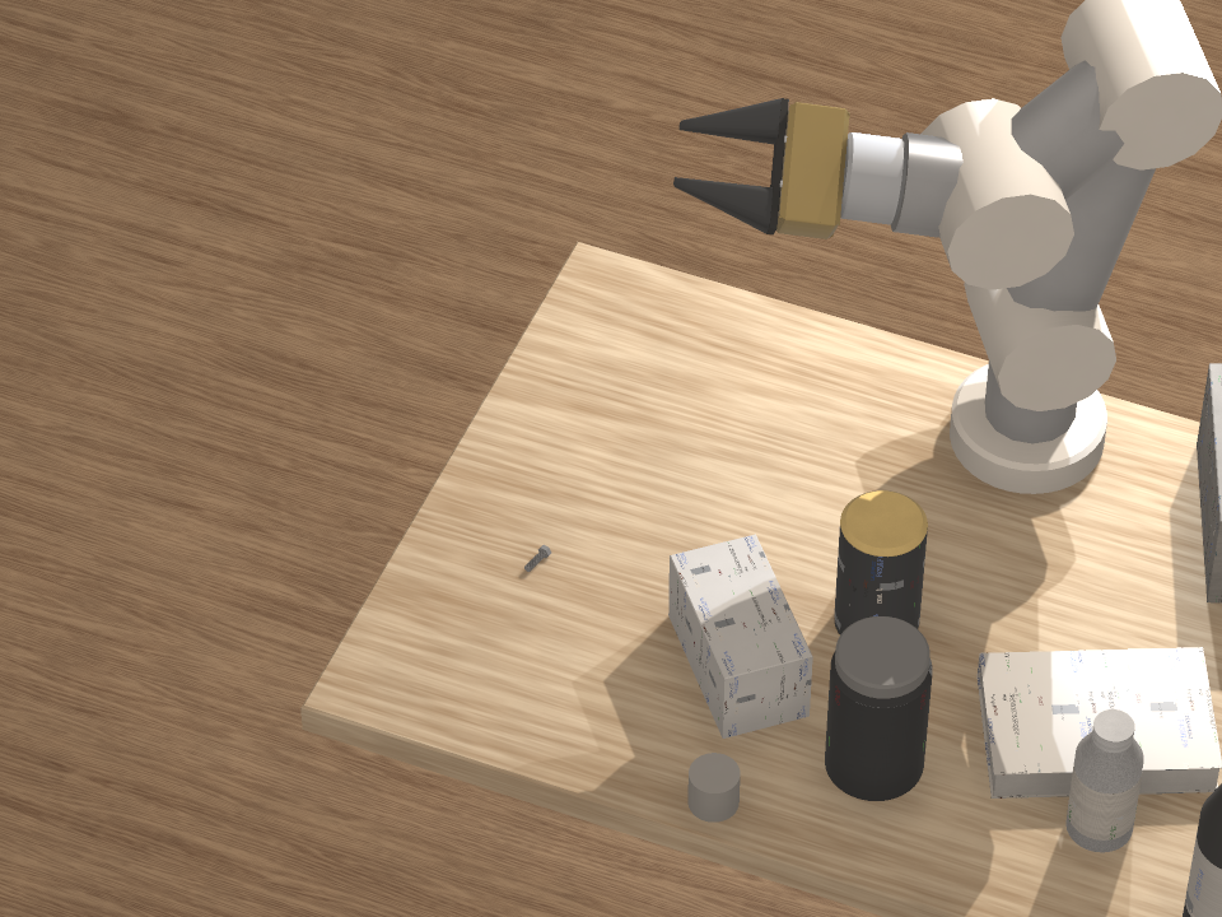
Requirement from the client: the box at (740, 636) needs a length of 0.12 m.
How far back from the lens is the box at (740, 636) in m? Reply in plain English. Relative to the camera, the box at (740, 636) sits at a depth of 3.04 m.
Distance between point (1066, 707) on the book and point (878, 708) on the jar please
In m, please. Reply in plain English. The vector from point (1066, 707) on the book to point (878, 708) on the jar has a length of 0.19 m.
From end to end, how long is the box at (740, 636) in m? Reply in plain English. The longest visible dimension of the box at (740, 636) is 0.15 m.
